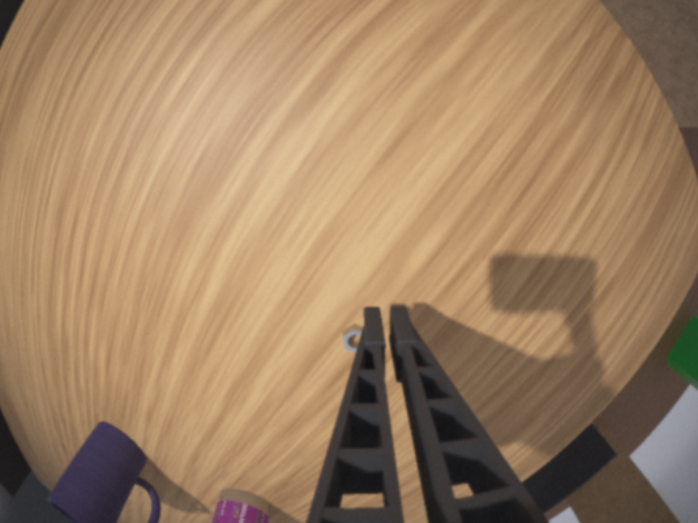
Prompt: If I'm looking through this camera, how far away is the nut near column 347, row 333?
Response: 14.8 cm

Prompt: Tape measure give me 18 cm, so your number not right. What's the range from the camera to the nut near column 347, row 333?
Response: 18 cm

